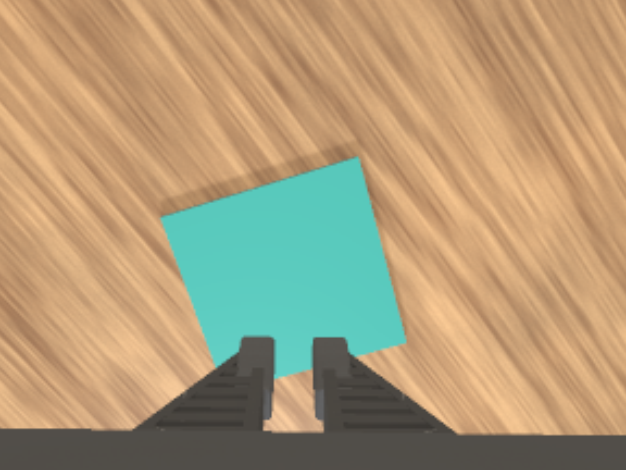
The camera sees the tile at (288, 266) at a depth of 21.9 centimetres.
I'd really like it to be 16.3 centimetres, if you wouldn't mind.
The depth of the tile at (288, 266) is 21.9 centimetres.
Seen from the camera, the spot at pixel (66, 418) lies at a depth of 23.1 centimetres.
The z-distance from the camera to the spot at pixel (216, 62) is 20.3 centimetres.
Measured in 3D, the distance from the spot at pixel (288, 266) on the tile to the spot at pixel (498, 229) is 7.7 centimetres.
